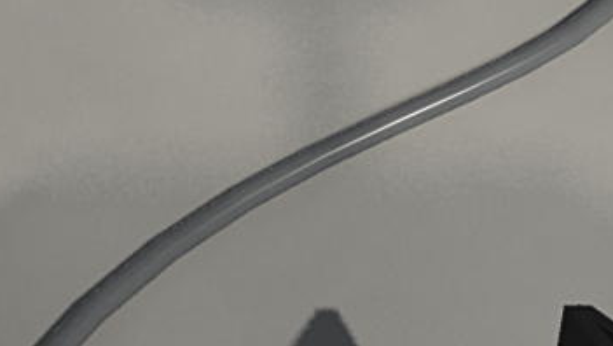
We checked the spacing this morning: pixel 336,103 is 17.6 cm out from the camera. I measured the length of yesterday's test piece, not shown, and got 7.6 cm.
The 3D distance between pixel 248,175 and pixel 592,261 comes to 8 cm.
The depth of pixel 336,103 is 17.6 cm.
